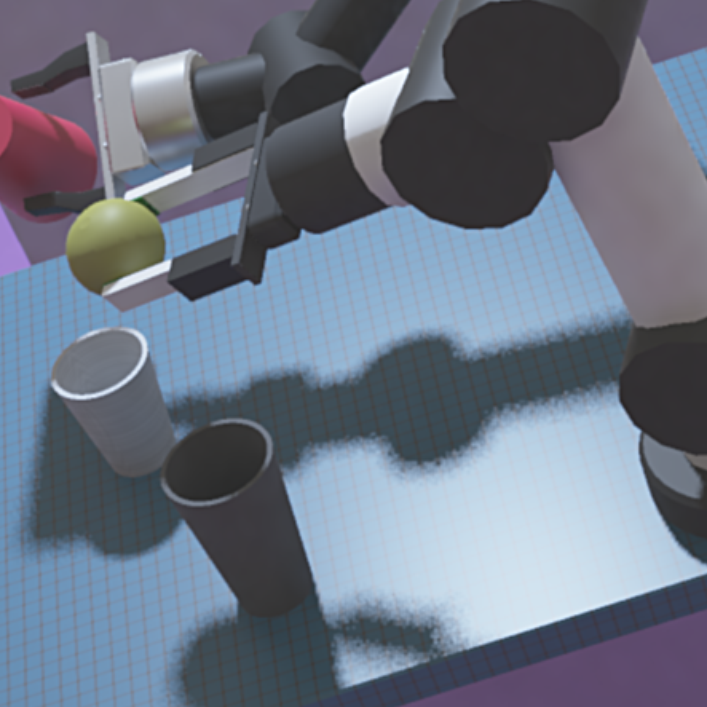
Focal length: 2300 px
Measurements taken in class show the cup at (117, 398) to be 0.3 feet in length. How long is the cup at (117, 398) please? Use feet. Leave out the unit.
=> 0.3
